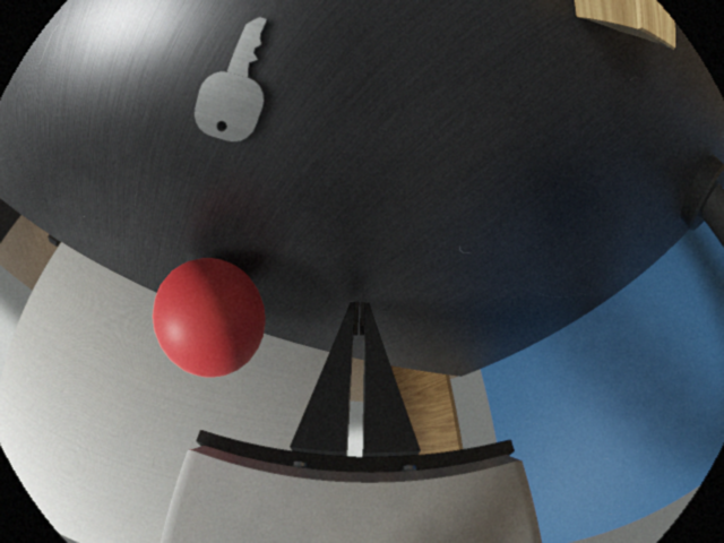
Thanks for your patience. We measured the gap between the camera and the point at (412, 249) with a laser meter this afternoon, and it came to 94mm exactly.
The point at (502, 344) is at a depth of 198mm.
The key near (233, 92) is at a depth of 43mm.
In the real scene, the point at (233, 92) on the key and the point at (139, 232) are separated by 72mm, point to point.
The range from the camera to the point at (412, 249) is 94mm.
